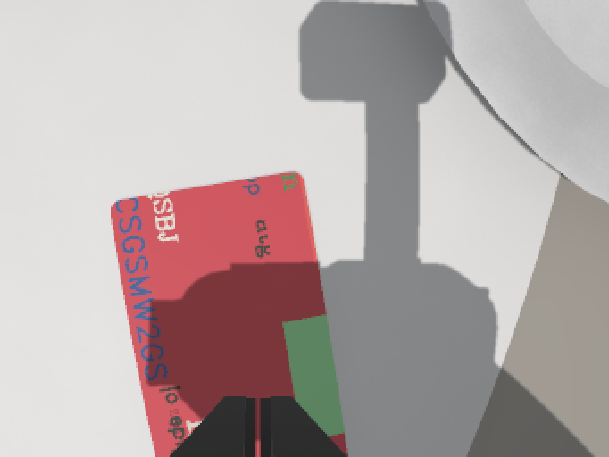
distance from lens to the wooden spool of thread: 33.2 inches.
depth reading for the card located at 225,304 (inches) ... 6.3
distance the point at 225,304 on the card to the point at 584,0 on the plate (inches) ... 6
